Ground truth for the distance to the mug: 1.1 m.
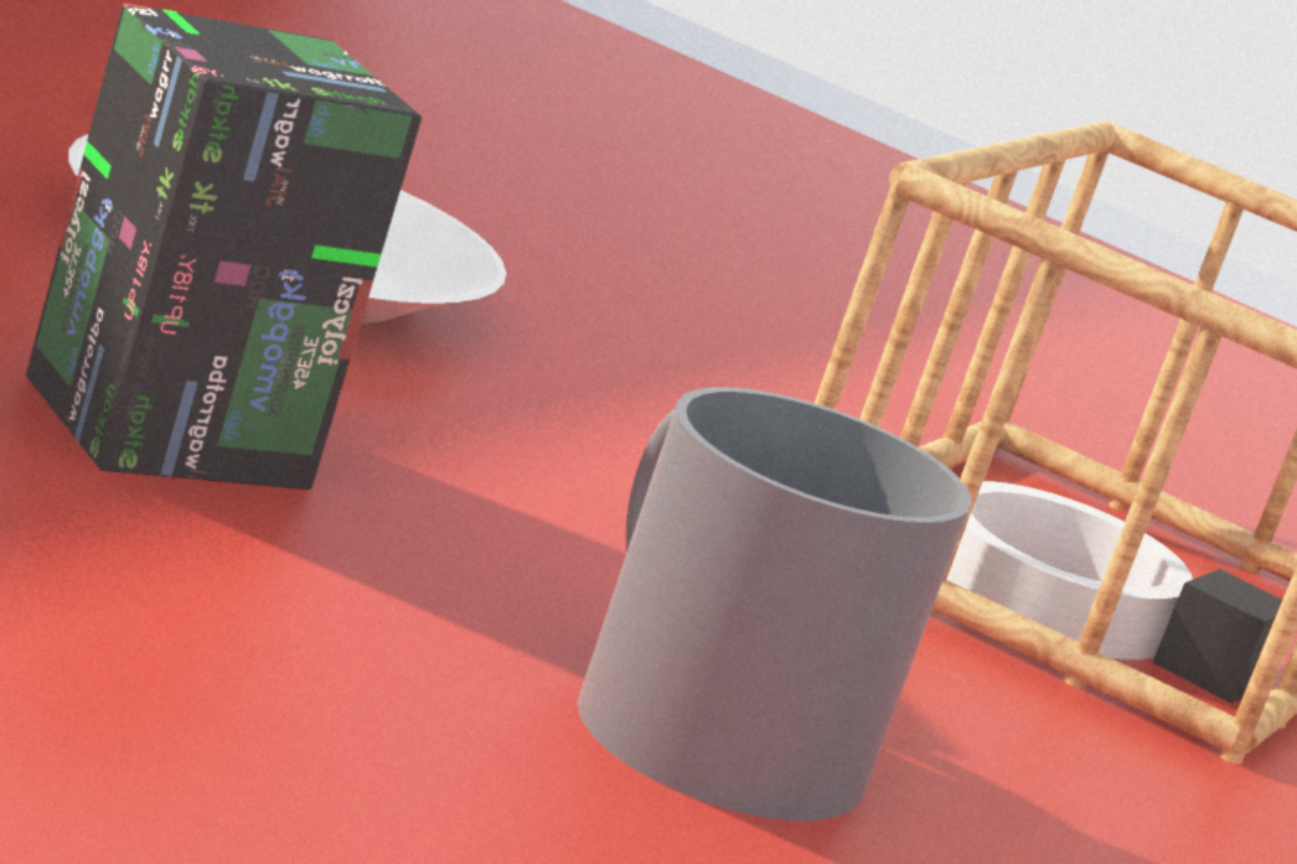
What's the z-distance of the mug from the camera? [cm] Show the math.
Distance = 110.0 cm (from the question)
So the depth is 110.0 cm.
